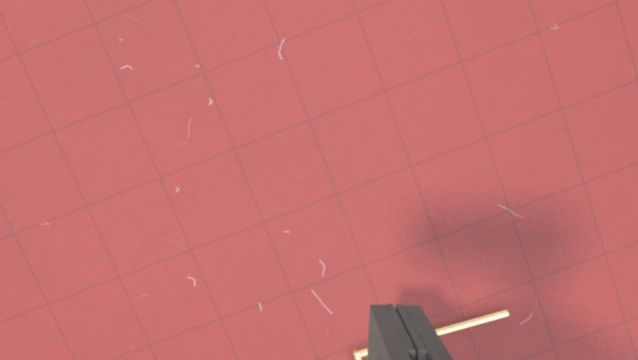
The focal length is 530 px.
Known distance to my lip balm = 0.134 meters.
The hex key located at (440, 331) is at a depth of 0.239 meters.
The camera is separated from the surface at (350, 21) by 0.222 meters.
